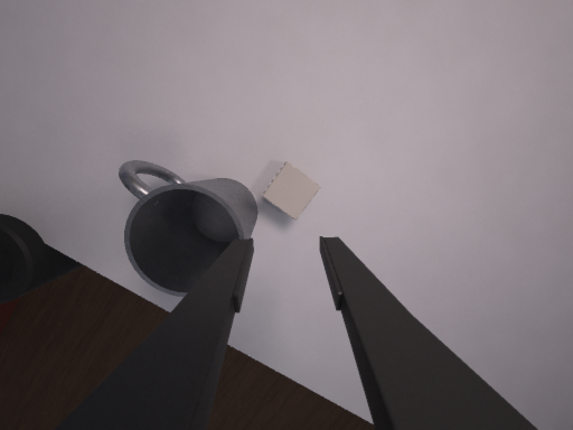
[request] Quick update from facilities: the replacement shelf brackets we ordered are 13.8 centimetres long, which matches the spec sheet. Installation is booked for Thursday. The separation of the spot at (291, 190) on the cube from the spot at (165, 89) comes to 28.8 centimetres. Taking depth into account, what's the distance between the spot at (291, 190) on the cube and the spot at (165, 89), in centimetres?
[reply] 28.8 centimetres
